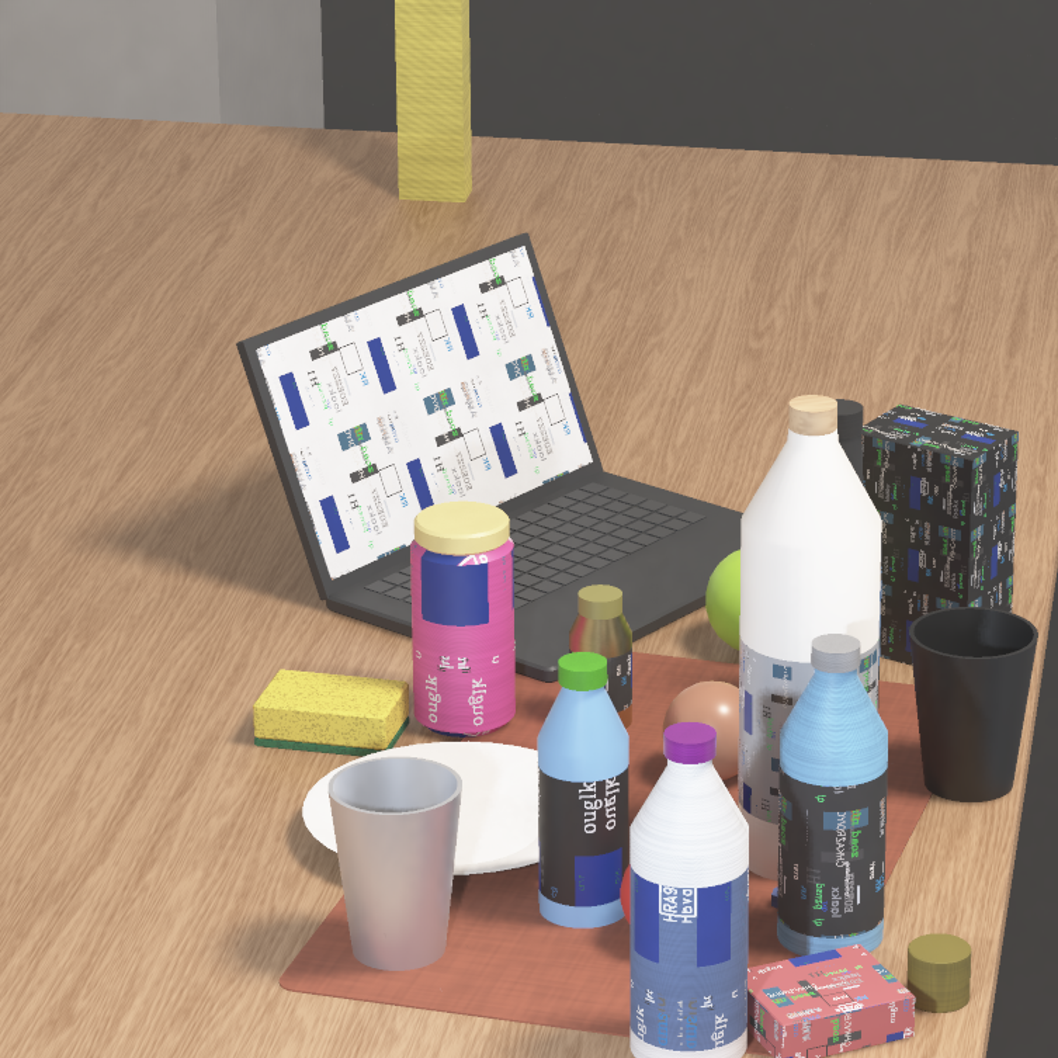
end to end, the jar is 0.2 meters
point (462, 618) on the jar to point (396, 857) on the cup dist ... 0.42 meters
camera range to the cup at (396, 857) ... 3.26 meters
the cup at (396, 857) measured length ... 0.16 meters
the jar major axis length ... 0.2 meters
